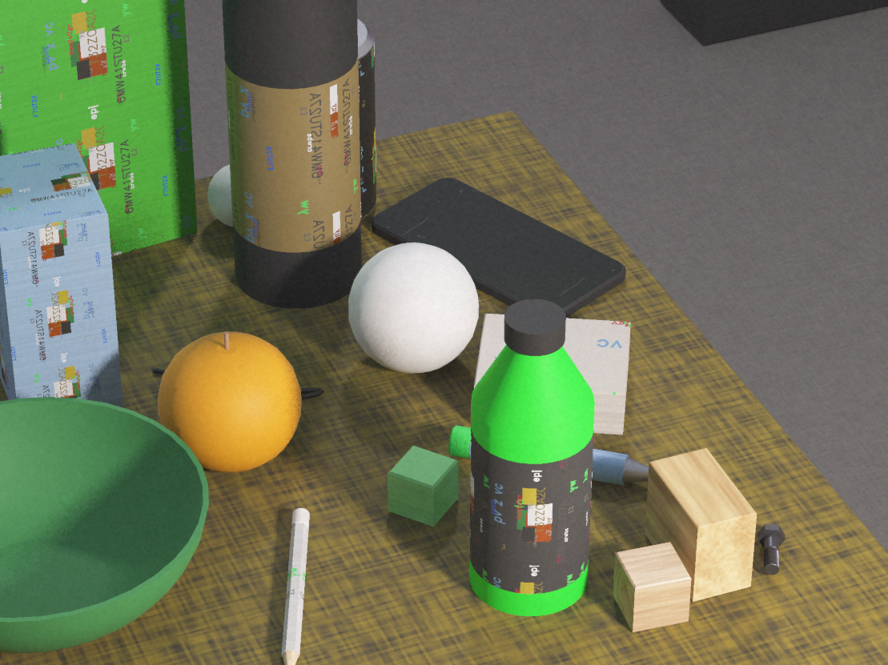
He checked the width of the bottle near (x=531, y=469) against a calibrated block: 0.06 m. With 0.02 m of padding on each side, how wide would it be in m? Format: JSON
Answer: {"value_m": 0.1}
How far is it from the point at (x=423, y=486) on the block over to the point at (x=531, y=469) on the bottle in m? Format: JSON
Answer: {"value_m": 0.11}
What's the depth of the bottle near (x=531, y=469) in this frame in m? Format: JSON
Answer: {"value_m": 1.42}
